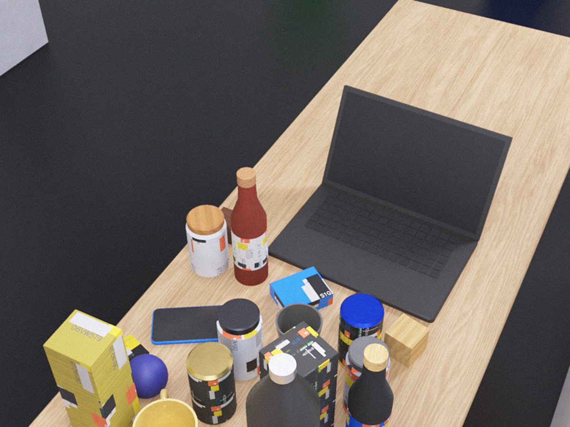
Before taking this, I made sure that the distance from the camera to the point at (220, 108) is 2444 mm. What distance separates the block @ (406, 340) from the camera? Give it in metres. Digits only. 0.982
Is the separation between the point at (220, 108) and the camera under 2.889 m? Yes
